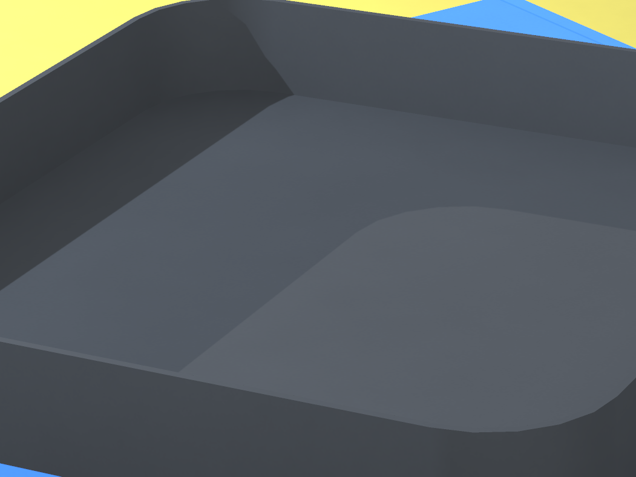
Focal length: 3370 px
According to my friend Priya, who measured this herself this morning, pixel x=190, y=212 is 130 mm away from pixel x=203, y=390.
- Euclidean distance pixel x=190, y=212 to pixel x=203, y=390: 130 mm
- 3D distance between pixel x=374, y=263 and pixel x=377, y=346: 40 mm
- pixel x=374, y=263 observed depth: 669 mm
